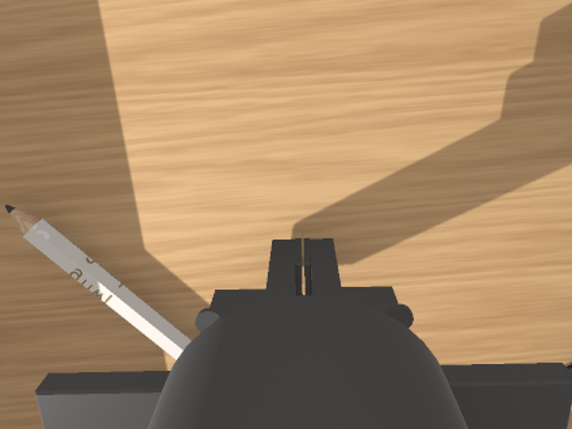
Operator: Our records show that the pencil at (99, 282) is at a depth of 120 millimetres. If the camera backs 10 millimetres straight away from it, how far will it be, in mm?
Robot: It works out to 130 millimetres.
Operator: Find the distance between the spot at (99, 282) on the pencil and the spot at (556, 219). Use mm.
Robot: Straight line: 118 millimetres.
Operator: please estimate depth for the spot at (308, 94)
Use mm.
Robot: Depth: 111 millimetres.
